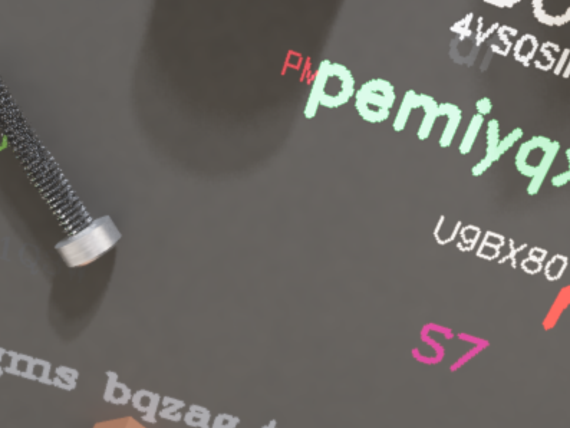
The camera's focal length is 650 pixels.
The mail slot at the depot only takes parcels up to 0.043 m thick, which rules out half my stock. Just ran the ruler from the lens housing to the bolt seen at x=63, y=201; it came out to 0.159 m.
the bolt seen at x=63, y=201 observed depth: 0.159 m
